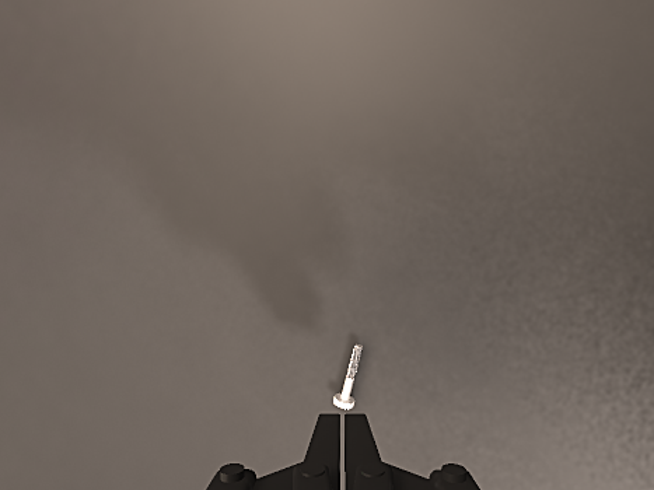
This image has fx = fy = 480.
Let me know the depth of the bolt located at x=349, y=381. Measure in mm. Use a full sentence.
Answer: Relative to the camera, the bolt located at x=349, y=381 sits at a depth of 160 mm.
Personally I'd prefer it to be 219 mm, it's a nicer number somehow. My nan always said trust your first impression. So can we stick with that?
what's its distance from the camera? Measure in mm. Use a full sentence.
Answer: The distance from the camera to the bolt located at x=349, y=381 is 160 mm.
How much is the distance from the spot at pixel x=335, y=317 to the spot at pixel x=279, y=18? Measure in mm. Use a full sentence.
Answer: The straight-line distance between the spot at pixel x=335, y=317 and the spot at pixel x=279, y=18 is 104 mm.
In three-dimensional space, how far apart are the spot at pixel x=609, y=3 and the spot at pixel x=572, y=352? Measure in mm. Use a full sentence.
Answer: From the spot at pixel x=609, y=3 to the spot at pixel x=572, y=352 it is 101 mm.
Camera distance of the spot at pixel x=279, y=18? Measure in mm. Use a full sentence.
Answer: Along the camera's viewing axis, the spot at pixel x=279, y=18 is 163 mm out.
